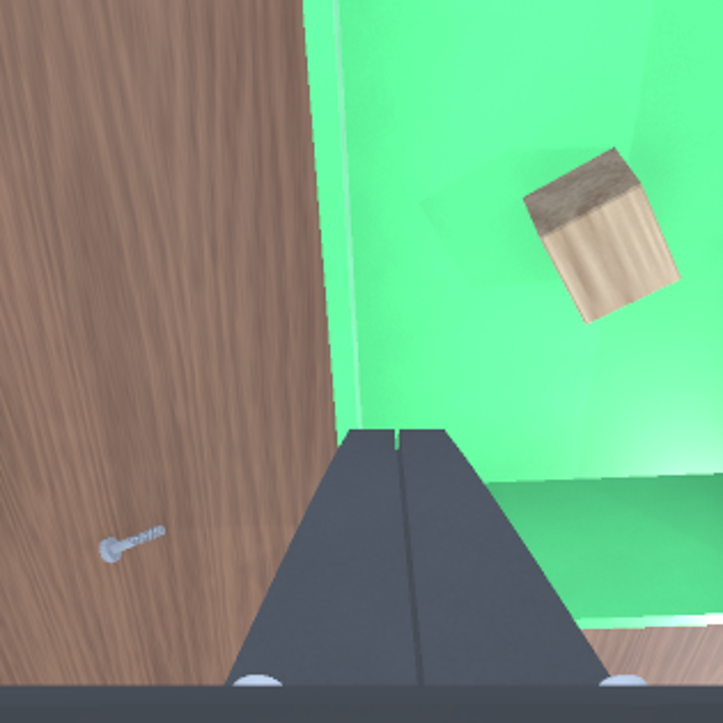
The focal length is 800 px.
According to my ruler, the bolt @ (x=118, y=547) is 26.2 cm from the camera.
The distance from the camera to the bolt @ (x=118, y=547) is 26.2 cm.
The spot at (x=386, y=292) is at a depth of 21.2 cm.
